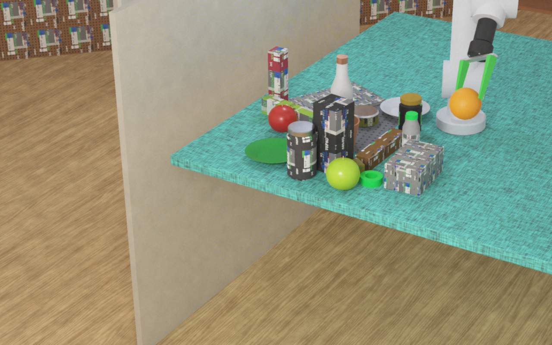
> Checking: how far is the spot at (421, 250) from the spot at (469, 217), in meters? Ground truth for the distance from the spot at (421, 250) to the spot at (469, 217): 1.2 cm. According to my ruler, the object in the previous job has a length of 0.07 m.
That 1.2 cm doesn't fit this picture. I'd estimate 1.22 m.
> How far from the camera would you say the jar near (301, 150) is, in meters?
Approximately 2.85 m.
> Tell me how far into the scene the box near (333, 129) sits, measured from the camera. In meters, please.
Approximately 2.85 m.
